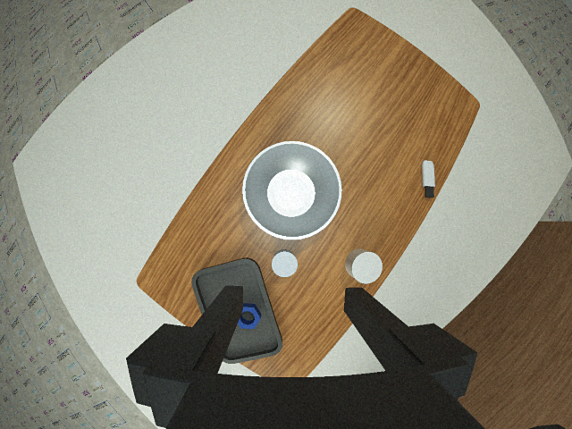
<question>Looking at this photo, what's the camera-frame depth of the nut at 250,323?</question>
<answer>The range from the camera to the nut at 250,323 is 34.7 centimetres.</answer>
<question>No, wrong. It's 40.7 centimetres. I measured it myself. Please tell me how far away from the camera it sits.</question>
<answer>The distance between the lens and the nut at 250,323 is 40.7 centimetres.</answer>
